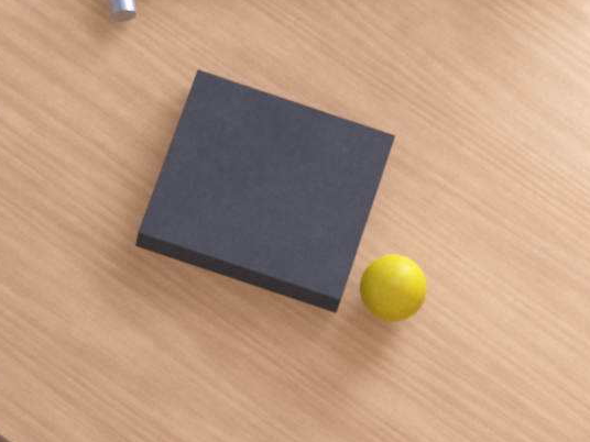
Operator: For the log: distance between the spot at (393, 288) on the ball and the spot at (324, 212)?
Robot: As the crow flies, the spot at (393, 288) on the ball to the spot at (324, 212) is 0.12m.
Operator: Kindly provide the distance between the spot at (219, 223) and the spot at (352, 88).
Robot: The 3D distance between the spot at (219, 223) and the spot at (352, 88) comes to 0.23m.
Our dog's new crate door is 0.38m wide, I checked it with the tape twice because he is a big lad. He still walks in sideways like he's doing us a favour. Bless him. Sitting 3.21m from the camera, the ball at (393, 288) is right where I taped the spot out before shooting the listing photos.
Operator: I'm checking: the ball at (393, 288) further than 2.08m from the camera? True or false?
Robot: True
